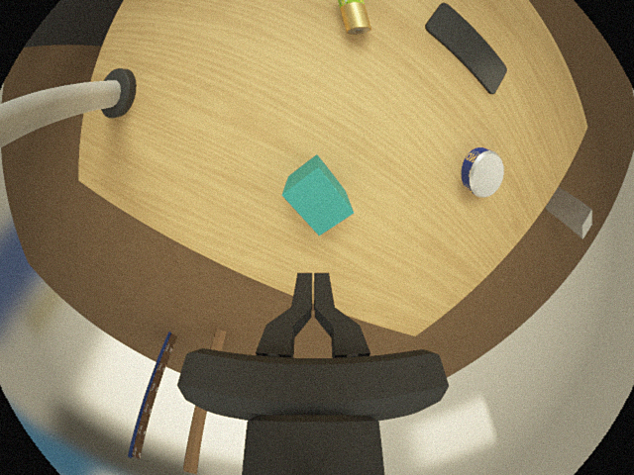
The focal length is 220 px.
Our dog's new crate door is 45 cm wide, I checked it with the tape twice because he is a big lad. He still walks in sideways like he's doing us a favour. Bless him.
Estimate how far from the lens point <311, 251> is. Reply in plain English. I'd say 39 cm.
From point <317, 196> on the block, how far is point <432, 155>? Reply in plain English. They're about 20.4 cm apart.
